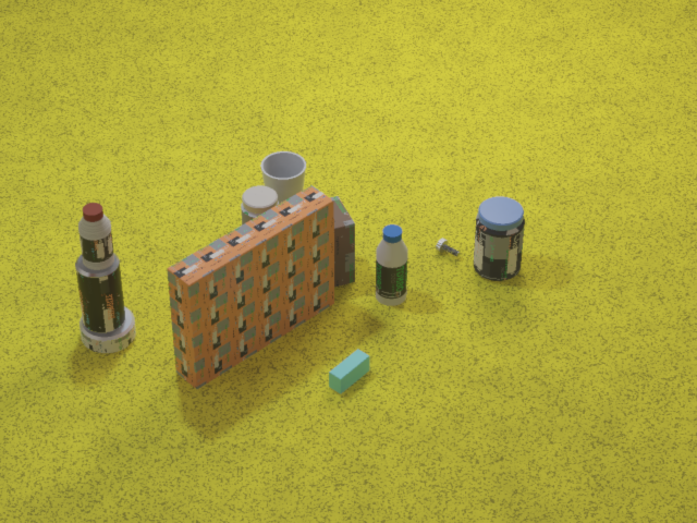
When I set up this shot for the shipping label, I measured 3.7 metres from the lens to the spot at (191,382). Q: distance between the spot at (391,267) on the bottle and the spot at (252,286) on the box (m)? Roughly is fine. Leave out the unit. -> 0.3
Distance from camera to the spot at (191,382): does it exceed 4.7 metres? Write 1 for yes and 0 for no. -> 0
